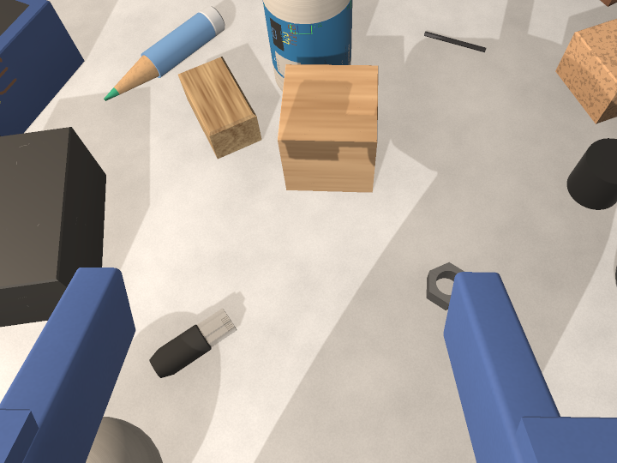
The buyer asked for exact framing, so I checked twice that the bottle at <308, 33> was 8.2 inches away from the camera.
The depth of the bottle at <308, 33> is 8.2 inches.
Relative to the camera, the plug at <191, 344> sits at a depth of 7.5 inches.
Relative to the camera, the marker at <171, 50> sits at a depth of 9.8 inches.
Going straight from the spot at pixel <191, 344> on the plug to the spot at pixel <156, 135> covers 4 inches.
